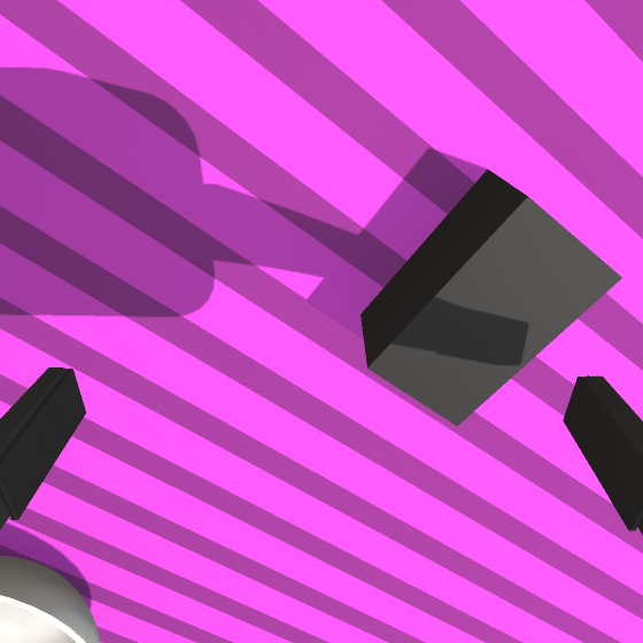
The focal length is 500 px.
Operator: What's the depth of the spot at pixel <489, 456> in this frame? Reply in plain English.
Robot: The range from the camera to the spot at pixel <489, 456> is 15.5 centimeters.
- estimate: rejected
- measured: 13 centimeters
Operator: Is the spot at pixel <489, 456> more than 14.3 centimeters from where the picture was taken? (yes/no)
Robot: No
